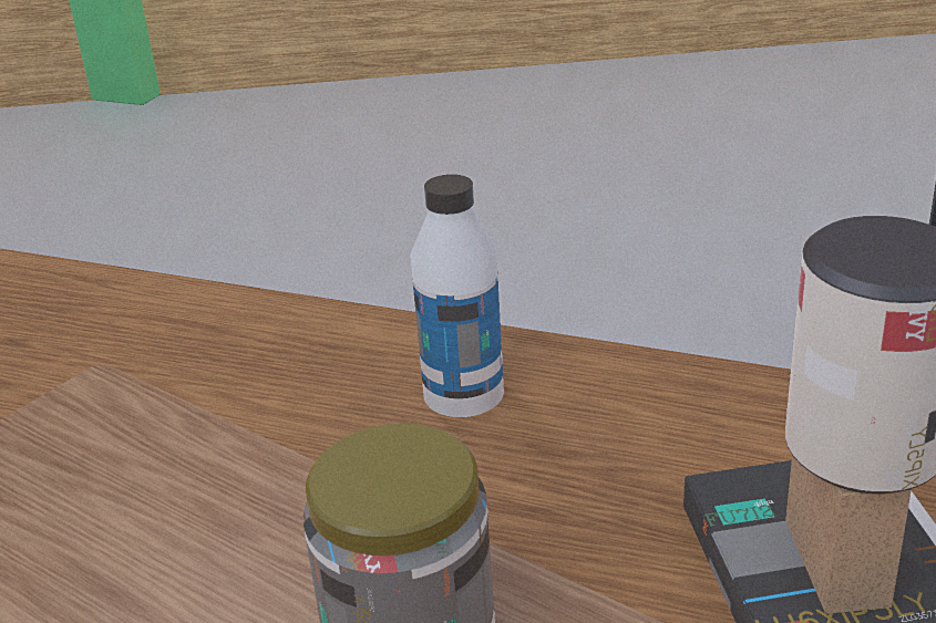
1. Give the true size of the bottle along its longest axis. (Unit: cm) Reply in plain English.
Along its longest axis, the bottle measures 16.2 centimetres.
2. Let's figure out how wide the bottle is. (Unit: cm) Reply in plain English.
The physical width of the bottle comes out to 5.2 centimetres.
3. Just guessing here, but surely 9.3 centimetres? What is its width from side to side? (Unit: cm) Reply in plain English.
The true width of the bottle is 5.2 centimetres.
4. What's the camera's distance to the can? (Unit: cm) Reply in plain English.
The can sits 47.8 centimetres from the camera.
